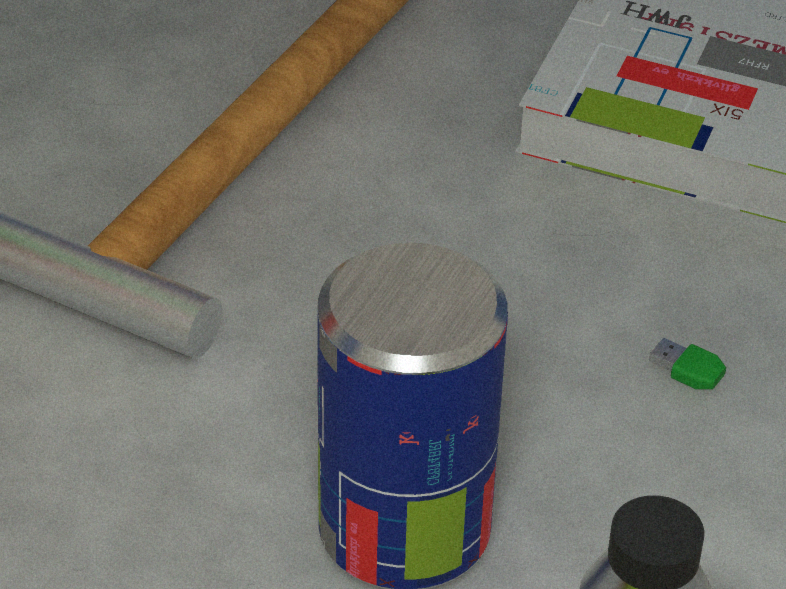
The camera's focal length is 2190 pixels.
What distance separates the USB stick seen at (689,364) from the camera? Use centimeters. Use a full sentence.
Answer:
The USB stick seen at (689,364) sits 90.4 centimetres from the camera.
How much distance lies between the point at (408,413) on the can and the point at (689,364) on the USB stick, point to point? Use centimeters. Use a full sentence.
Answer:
Between the point at (408,413) on the can and the point at (689,364) on the USB stick, the distance is 19.1 centimetres.
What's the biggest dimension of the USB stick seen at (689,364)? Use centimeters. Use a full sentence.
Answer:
The longest visible dimension of the USB stick seen at (689,364) is 3.1 centimetres.
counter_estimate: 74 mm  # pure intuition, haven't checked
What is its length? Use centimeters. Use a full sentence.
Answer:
The true length of the USB stick seen at (689,364), not its pixel size, is 3.1 centimetres.
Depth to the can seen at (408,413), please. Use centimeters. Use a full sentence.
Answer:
The depth of the can seen at (408,413) is 74.8 centimetres.
